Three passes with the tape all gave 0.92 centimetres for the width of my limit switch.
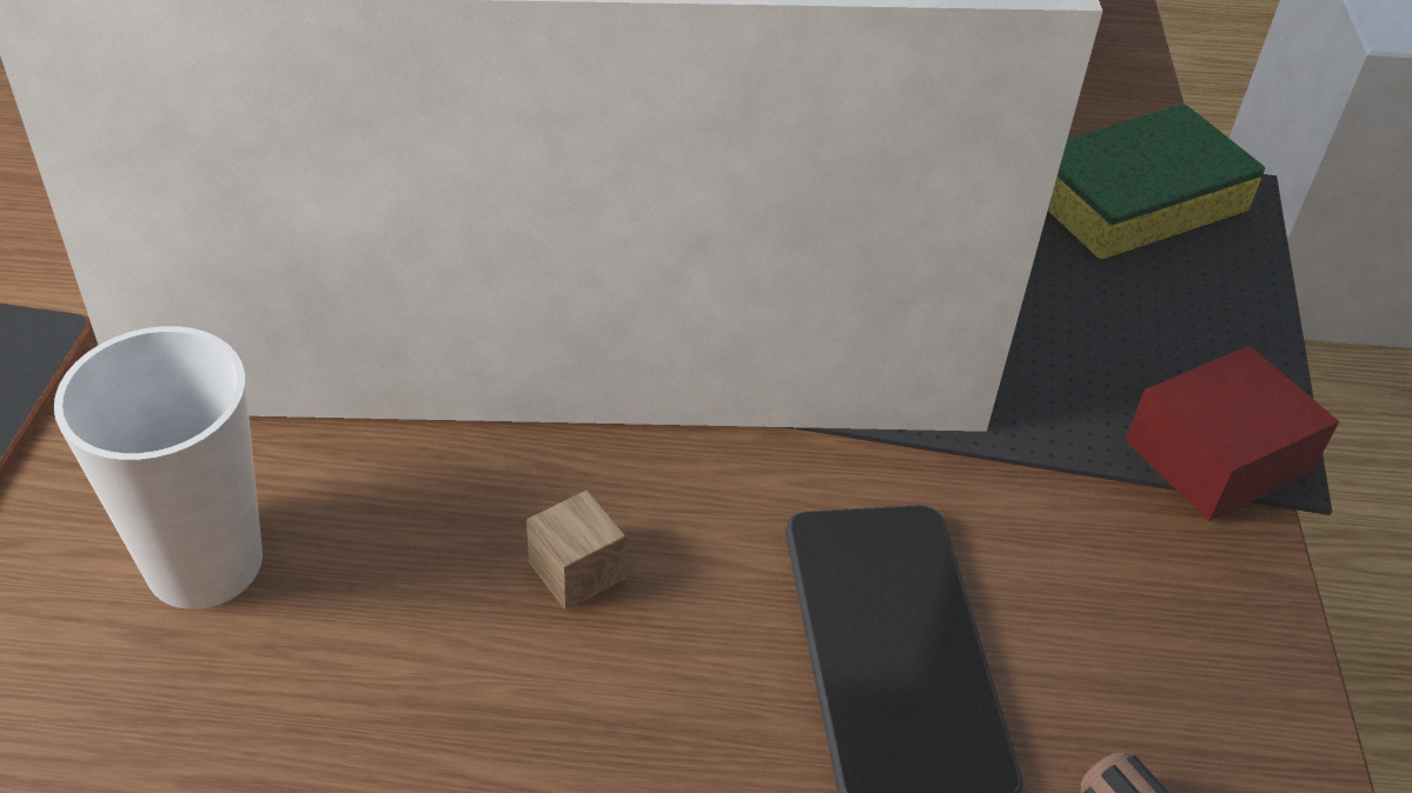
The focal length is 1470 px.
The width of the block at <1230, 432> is 7 centimetres.
